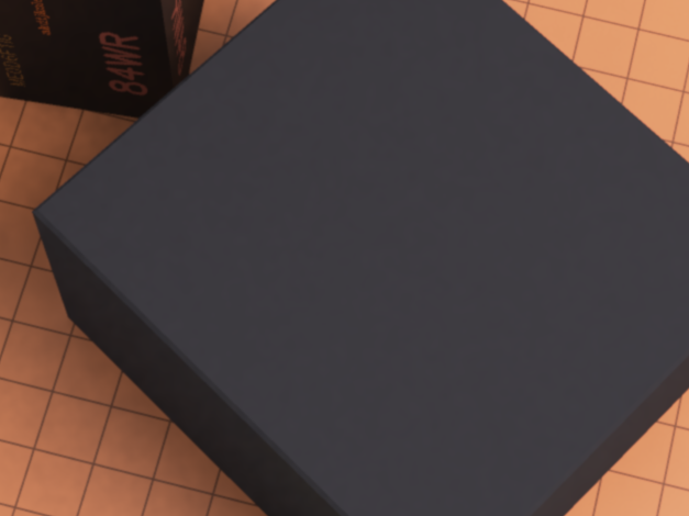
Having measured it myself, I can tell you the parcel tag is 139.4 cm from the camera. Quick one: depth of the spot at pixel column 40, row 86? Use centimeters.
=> 40 cm
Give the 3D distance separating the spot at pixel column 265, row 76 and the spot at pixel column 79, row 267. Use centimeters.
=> 4.7 cm
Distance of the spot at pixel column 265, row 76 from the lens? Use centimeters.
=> 34.8 cm
